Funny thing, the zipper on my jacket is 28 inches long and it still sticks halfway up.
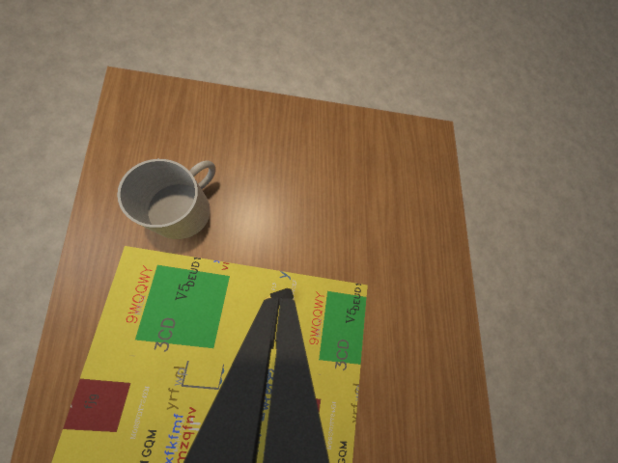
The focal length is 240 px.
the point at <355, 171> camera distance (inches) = 18
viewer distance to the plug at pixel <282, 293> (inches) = 15
